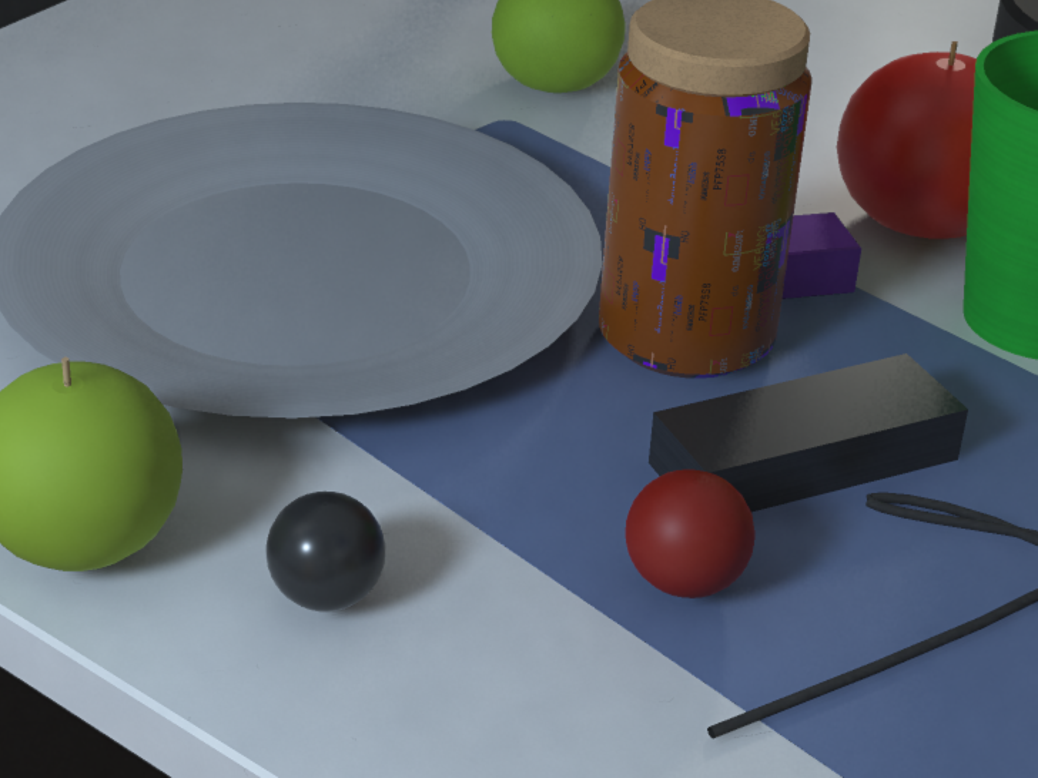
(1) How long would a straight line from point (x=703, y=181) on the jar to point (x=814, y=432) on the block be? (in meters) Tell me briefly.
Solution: Estimated: 0.099 meters.
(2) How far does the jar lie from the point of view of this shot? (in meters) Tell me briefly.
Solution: Roughly 0.726 meters from the viewpoint.
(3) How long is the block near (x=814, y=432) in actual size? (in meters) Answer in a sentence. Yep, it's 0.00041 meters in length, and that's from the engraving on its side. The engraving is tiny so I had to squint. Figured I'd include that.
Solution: Roughly 0.114 meters. The 0.00041 meters figure must have the wrong number or unit.
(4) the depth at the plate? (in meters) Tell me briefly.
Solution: 0.849 meters from the camera.
